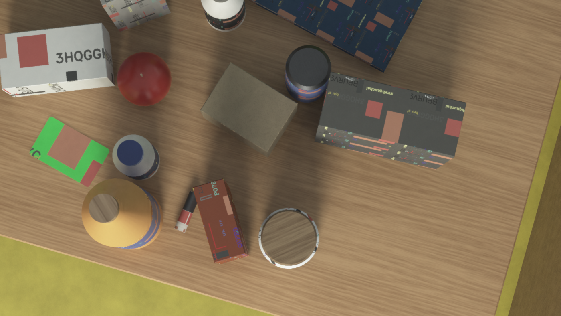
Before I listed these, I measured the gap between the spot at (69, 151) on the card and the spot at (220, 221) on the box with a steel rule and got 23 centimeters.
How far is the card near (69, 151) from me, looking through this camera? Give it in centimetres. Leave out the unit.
148

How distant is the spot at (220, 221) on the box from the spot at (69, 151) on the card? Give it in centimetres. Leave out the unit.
23

